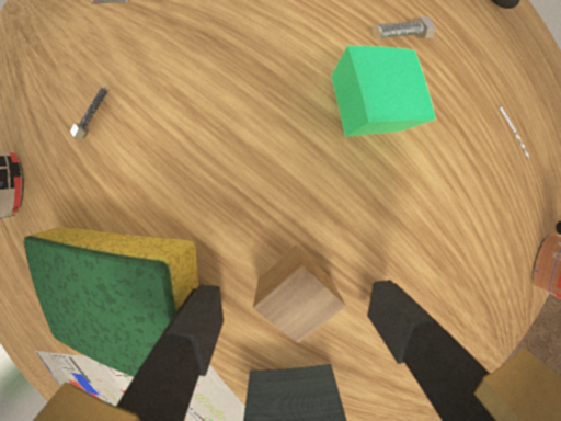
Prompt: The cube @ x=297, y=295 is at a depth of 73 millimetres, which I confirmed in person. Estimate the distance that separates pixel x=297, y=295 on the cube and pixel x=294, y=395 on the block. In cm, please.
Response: 6.4 centimetres

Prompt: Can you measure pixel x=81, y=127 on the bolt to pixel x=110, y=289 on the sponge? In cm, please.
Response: 8.6 centimetres

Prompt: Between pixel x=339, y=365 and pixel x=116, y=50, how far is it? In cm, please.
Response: 22.4 centimetres

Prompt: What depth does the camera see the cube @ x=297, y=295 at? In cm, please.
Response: 7.3 centimetres

